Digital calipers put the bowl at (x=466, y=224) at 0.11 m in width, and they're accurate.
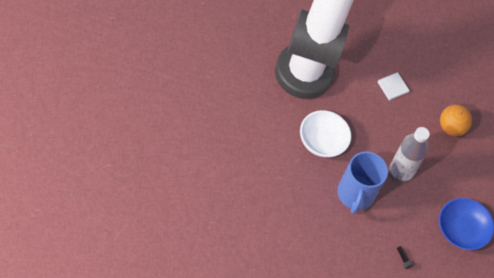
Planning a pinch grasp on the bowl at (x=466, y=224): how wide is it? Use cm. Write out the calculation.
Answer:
Physical span ≈ 11.0 cm, as given
There's nothing to calculate: the width is 11.0 cm.
